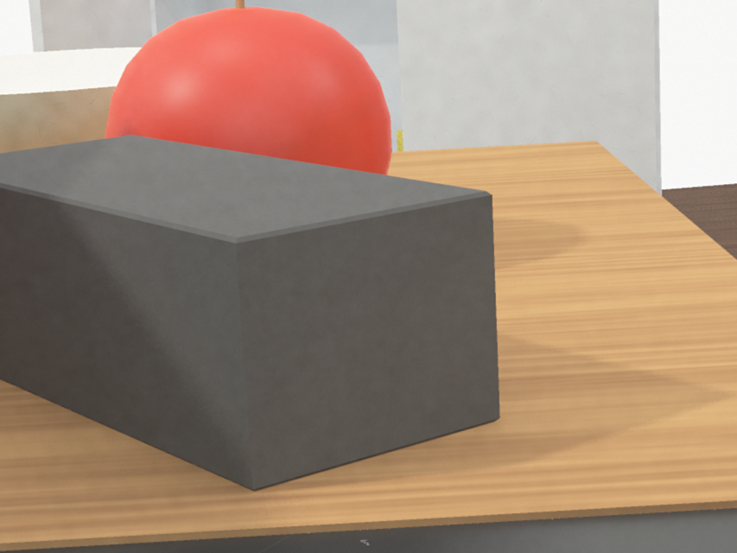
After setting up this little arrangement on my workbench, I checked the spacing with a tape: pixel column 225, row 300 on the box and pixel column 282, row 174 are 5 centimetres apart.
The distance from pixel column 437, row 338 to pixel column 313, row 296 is 2.3 centimetres.
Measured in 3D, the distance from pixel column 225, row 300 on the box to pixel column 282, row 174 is 5 centimetres.
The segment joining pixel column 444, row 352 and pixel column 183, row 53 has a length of 11.9 centimetres.
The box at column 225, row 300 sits 22.5 centimetres from the camera.
